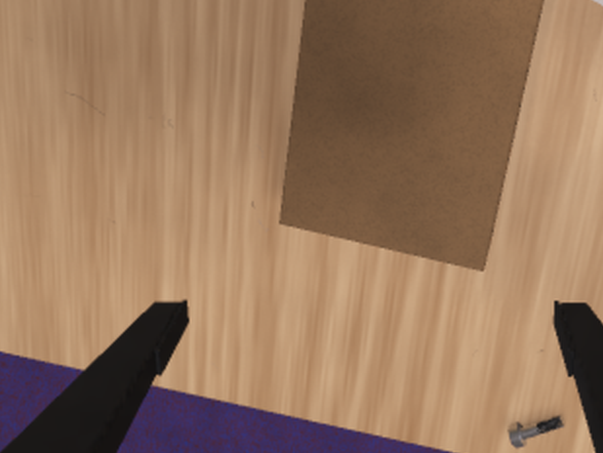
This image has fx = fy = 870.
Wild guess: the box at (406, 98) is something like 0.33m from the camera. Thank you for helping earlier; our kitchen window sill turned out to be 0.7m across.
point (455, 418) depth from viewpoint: 0.36m.
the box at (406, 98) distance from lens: 0.28m.
